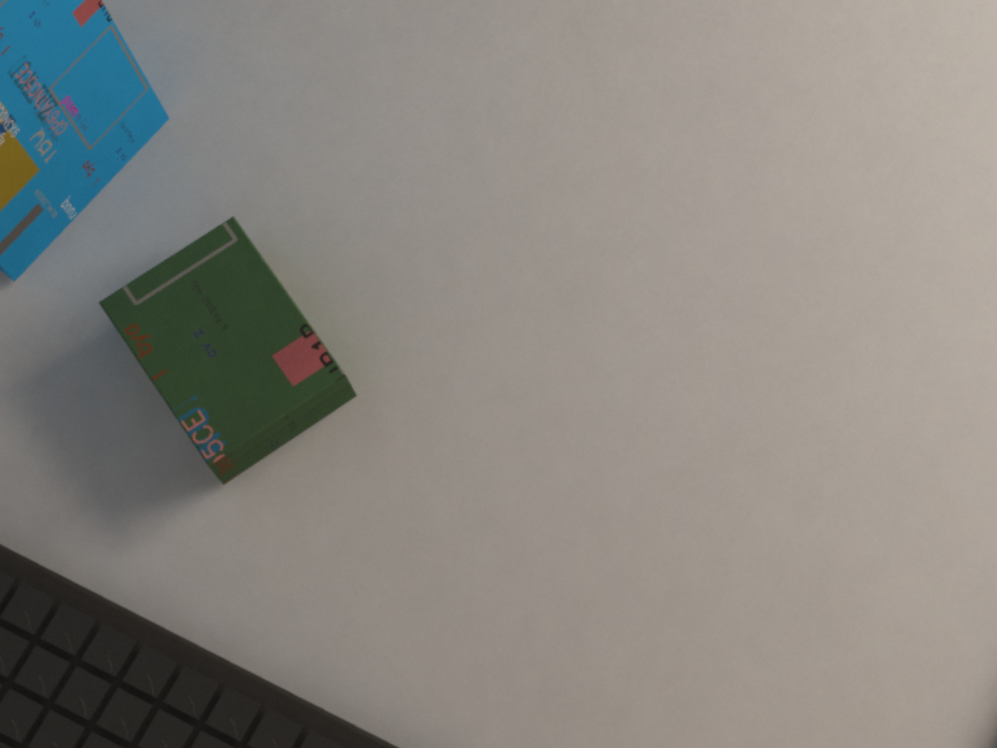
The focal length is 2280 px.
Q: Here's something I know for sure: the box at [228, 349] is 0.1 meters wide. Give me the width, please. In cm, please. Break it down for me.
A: Physical size = 10.0 cm (from the question)
Answer: 10.0 cm
